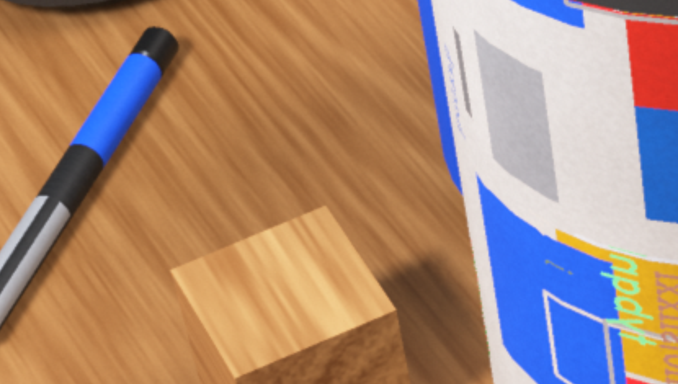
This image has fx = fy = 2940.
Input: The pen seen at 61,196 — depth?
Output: I'd estimate 0.522 m.
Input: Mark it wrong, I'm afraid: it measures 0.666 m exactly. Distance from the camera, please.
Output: The stated value is 0.666 m.
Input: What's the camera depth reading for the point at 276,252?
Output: That's 0.604 m.
